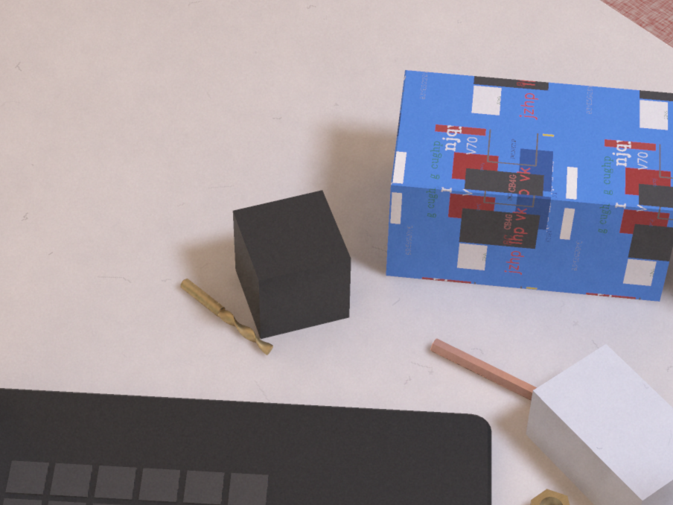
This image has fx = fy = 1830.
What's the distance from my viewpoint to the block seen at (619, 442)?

77.3 cm.

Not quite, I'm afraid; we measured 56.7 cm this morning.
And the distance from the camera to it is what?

According to the information above, 56.7 cm.

